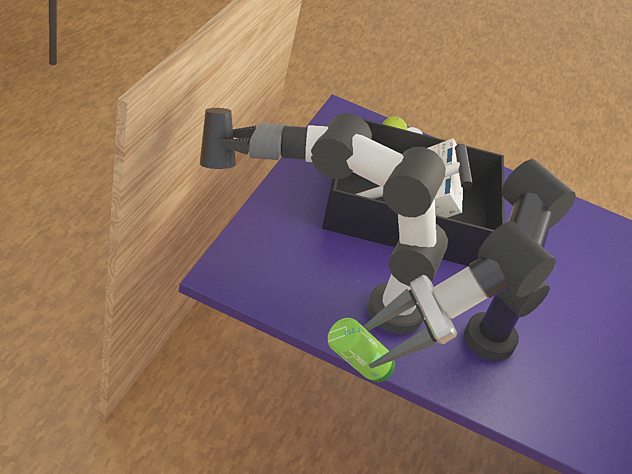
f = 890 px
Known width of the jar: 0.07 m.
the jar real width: 0.07 m
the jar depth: 1.68 m
